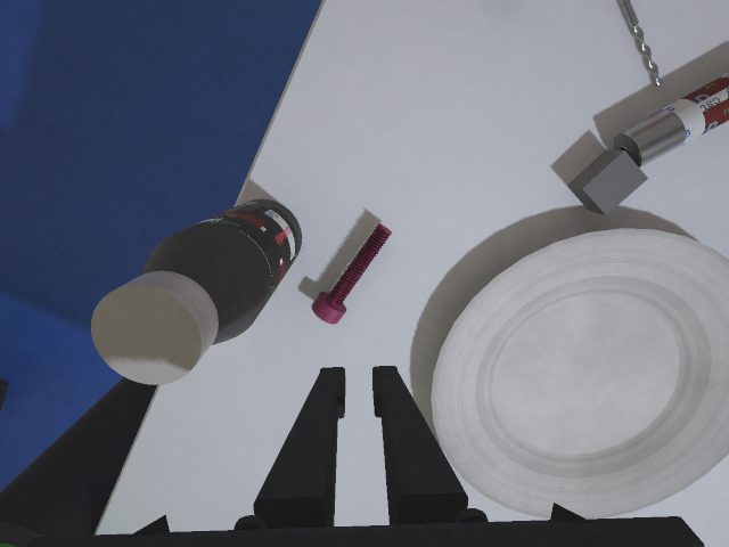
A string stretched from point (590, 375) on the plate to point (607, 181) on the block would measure 123 millimeters.
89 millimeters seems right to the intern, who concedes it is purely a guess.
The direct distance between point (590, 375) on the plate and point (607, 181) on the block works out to 123 millimeters.
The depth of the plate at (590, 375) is 253 millimeters.
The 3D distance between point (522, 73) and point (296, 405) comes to 237 millimeters.
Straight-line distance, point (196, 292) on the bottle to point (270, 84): 874 millimeters.
